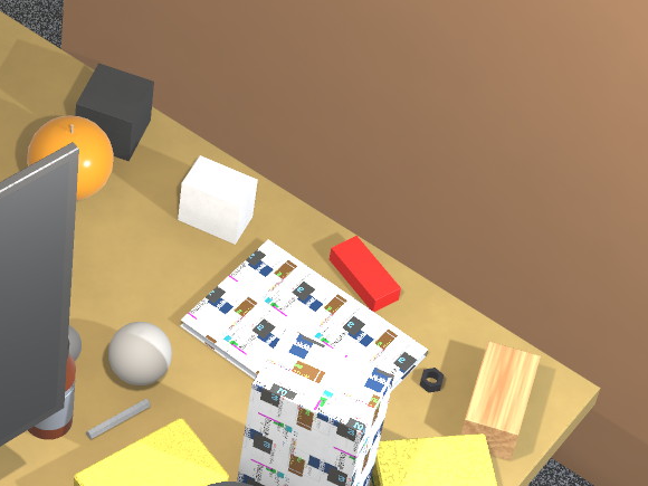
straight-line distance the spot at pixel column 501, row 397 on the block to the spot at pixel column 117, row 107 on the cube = 0.46 m
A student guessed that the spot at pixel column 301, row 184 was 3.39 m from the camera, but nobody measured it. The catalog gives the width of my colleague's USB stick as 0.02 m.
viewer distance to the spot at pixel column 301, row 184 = 3.12 m
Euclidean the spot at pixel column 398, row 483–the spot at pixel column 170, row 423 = 0.2 m
